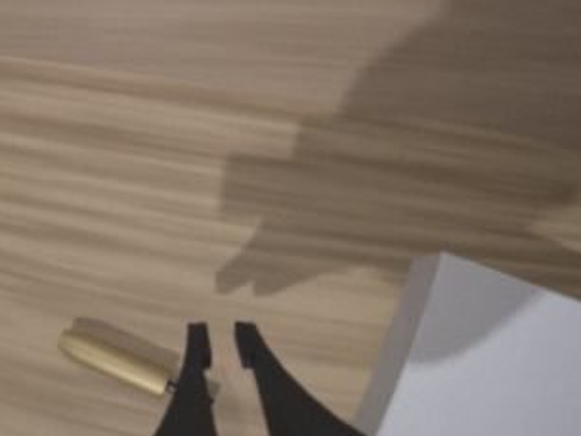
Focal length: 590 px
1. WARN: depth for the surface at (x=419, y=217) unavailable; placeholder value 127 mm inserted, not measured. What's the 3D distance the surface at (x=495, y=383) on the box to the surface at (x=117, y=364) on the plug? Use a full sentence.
Between the surface at (x=495, y=383) on the box and the surface at (x=117, y=364) on the plug, the distance is 100 mm.
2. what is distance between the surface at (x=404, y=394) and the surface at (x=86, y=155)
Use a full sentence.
As the crow flies, the surface at (x=404, y=394) to the surface at (x=86, y=155) is 114 mm.
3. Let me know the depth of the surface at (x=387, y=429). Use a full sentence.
The distance from the camera to the surface at (x=387, y=429) is 139 mm.
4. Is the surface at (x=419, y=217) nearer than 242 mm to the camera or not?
yes
